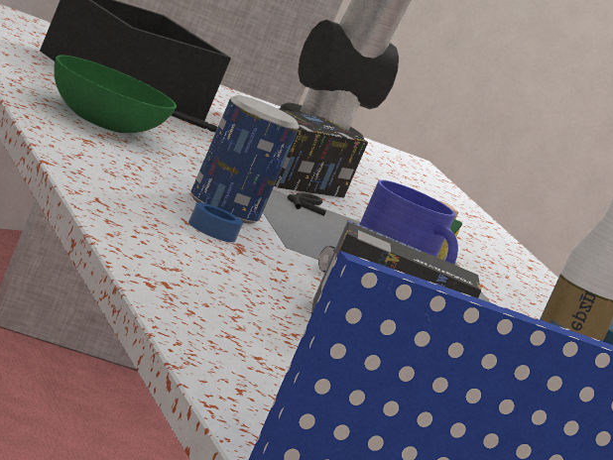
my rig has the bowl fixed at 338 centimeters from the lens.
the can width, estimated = 9 centimeters
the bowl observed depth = 338 centimeters
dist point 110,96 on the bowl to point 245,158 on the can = 27 centimeters
